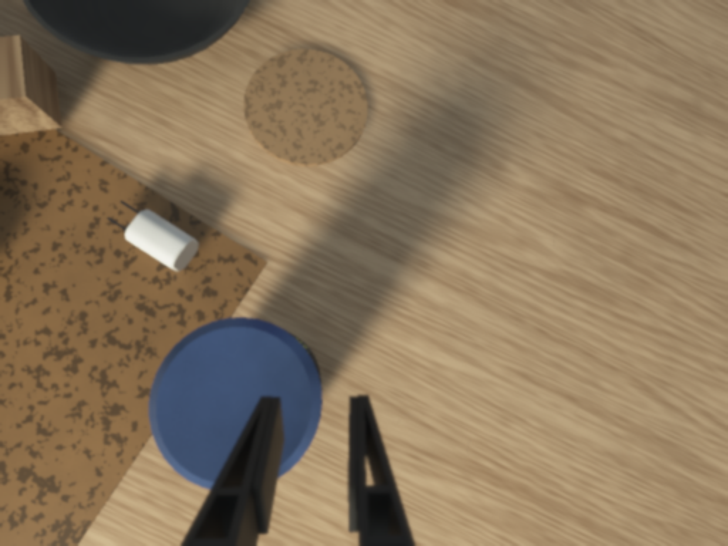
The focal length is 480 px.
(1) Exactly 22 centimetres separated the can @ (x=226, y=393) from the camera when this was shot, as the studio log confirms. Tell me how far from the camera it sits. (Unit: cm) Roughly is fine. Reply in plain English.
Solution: It's 22 centimetres.
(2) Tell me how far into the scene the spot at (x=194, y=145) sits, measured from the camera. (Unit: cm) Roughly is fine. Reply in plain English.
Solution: The depth is 39 centimetres.
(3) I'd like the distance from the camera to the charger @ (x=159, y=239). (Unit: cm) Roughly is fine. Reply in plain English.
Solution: It's 34 centimetres away.
